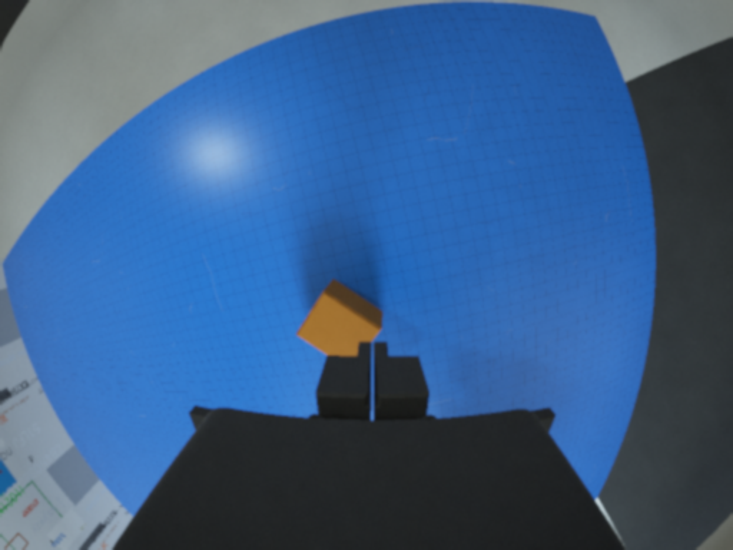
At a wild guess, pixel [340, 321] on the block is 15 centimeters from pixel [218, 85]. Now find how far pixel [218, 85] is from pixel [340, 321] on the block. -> ~19 centimeters
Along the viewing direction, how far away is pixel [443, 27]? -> The camera is 14 centimeters from pixel [443, 27].
